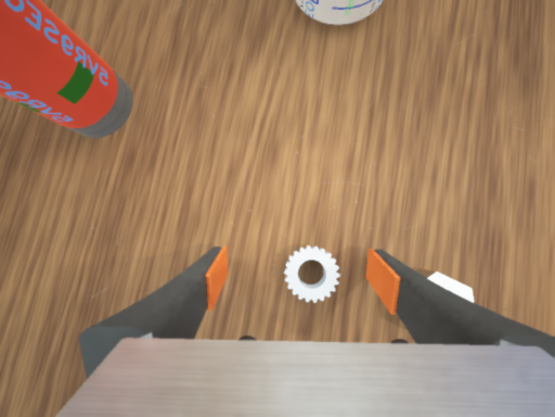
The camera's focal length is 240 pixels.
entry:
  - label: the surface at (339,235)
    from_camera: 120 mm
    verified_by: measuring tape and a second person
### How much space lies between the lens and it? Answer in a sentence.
The camera is 120 mm from the surface at (339,235).

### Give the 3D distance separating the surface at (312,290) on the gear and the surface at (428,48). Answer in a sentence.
It comes to 141 mm.

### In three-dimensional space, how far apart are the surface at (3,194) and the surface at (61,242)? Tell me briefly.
Straight line: 46 mm.

